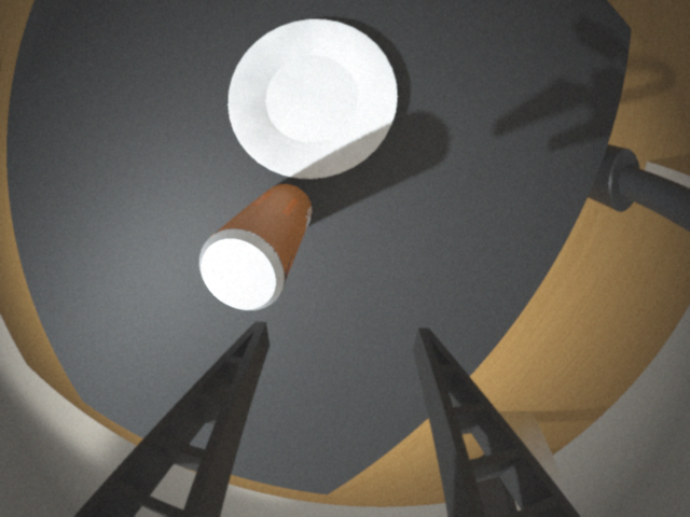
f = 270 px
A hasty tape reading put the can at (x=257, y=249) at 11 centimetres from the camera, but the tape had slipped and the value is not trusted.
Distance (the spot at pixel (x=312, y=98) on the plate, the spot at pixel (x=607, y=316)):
220 centimetres
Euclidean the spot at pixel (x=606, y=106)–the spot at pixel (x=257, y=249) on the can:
42.5 centimetres
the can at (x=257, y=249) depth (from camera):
13.5 centimetres
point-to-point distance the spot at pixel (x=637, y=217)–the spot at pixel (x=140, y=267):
212.1 centimetres
